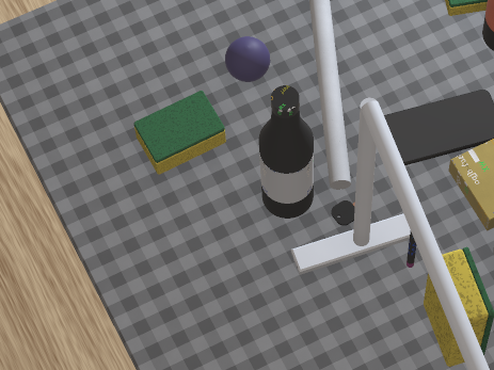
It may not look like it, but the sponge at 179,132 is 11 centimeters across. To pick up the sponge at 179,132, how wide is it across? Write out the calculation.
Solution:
True span = 11.0 cm (as stated)
Answer: 11.0 cm
